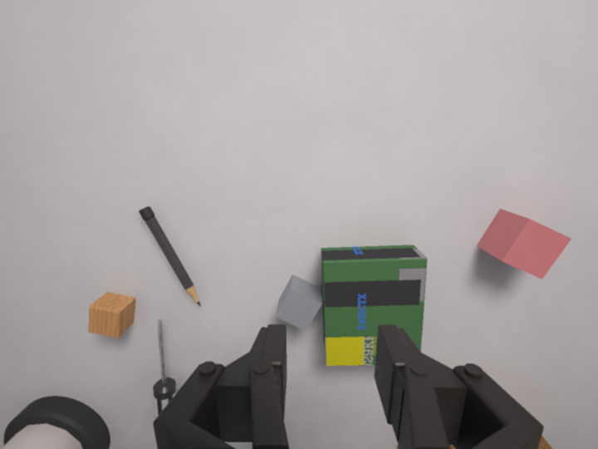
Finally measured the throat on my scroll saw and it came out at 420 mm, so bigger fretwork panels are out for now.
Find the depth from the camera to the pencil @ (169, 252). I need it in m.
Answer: approximately 0.242 m
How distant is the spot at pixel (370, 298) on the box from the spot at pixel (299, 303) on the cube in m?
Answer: approximately 0.052 m
